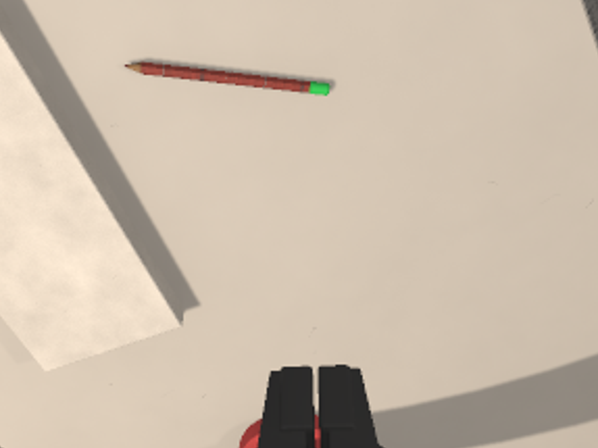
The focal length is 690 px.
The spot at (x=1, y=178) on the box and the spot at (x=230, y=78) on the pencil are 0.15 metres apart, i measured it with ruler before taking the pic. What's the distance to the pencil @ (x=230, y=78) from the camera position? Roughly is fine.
approximately 0.42 metres
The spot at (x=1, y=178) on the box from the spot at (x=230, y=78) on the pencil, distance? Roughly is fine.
0.15 metres
